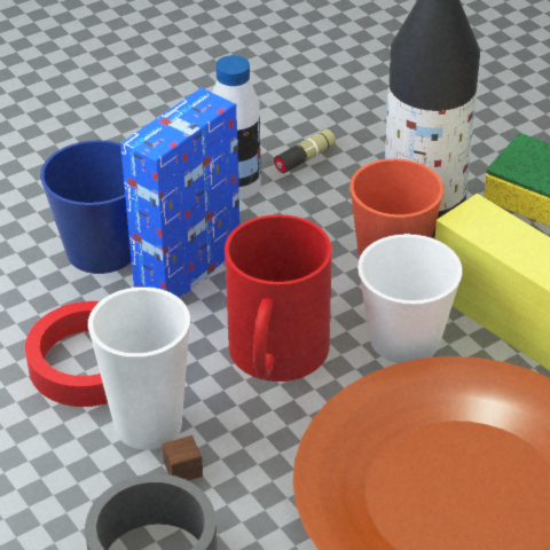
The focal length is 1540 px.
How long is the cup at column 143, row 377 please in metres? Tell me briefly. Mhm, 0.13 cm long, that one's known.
I think there's been a mix-up: it looks like 0.126 m, not 0.13 cm.
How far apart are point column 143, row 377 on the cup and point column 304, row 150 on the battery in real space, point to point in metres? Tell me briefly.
0.399 m or so.
